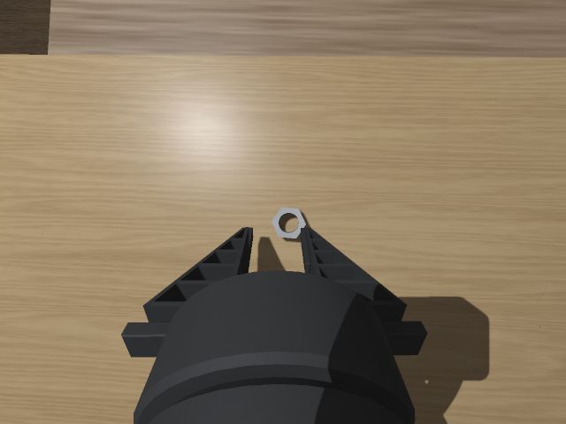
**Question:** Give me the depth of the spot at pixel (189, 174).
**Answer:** about 18.4 centimetres

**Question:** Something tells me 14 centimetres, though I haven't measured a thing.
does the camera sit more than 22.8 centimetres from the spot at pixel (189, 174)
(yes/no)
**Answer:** no

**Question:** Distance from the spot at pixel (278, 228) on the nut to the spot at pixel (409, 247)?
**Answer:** about 8.8 centimetres

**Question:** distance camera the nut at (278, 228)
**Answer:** about 17 centimetres

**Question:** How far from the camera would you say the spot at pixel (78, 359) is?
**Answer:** about 18.7 centimetres

